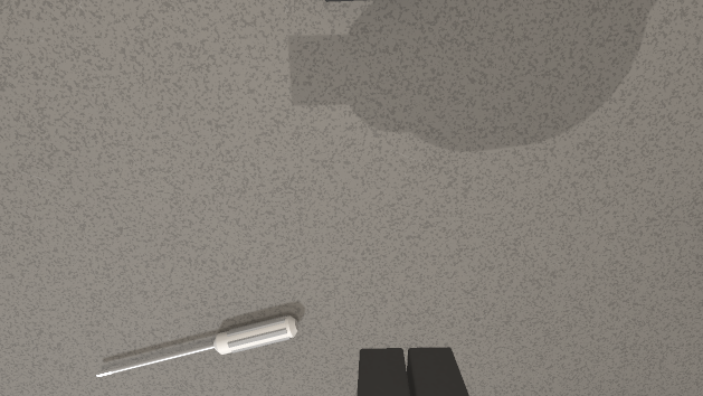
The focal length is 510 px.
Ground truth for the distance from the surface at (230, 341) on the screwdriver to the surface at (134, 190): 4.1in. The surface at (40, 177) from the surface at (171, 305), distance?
4in

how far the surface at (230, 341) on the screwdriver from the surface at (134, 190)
4.1in

